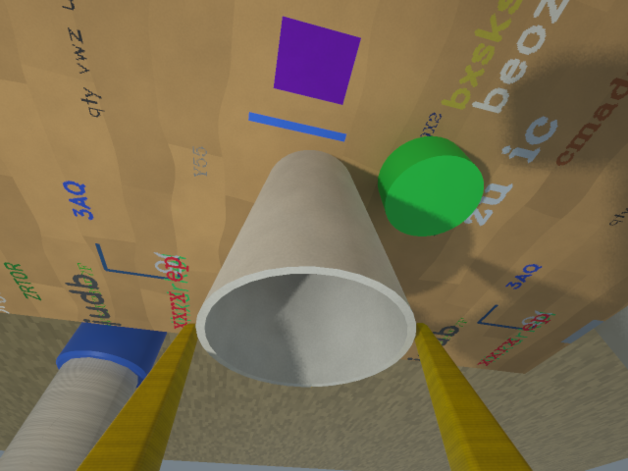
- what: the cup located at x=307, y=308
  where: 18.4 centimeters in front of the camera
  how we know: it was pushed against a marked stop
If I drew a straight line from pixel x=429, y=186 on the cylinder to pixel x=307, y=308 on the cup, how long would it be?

Straight line: 10.9 centimeters.

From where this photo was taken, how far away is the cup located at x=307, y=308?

It's 18.4 centimeters away.

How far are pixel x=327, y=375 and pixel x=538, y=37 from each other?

Straight line: 21.5 centimeters.

